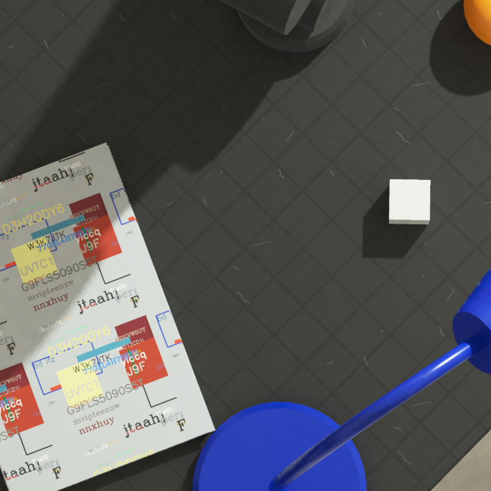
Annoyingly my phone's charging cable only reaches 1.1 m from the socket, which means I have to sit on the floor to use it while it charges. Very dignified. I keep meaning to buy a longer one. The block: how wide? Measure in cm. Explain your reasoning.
Distance from the camera ≈ 164.4 cm
Endpoints: (389, 201), (429, 202)
Span in pixels = sqrt((429 - 389)^2 + (202 - 201)^2) = 40 px
Focal length ≈ 2180 px
Physical span = distance from the camera * span in pixels / focal length = 164.4 * 40 / 2180 = 3.0 cm
